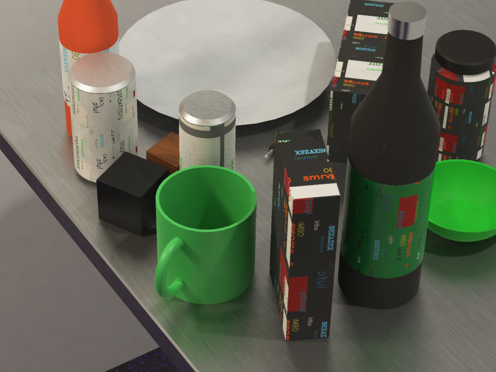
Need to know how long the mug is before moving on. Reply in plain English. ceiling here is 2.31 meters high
Around 0.13 meters, longest side.
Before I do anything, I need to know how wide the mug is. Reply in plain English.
I'd estimate 0.09 meters.
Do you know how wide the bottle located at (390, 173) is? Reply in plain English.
My estimate is 0.07 meters.
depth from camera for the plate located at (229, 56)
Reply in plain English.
1.6 meters.
